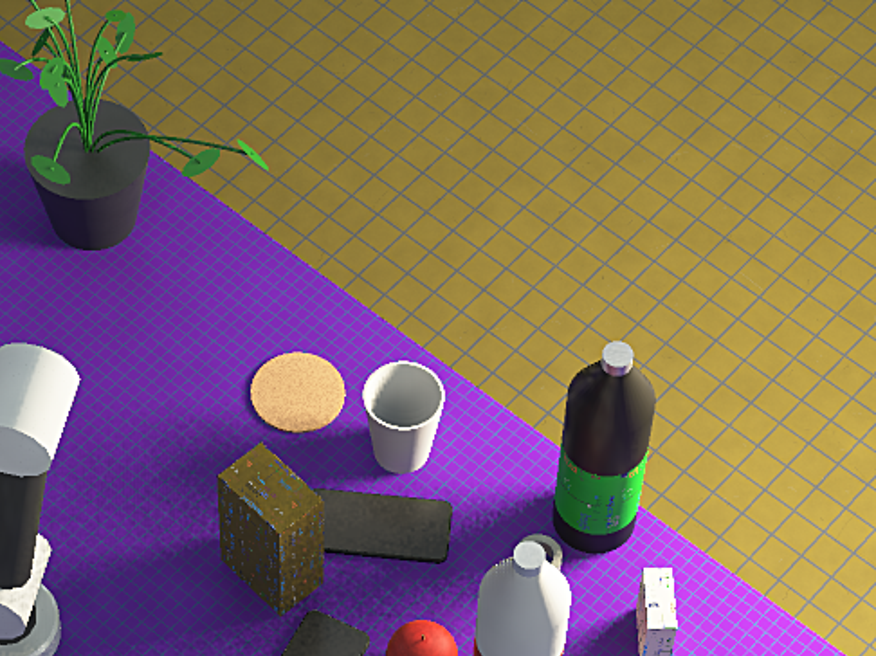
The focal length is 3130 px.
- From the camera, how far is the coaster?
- 11.1 feet
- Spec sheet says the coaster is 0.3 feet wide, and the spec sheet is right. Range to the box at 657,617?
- 9.5 feet
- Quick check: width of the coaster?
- 0.3 feet
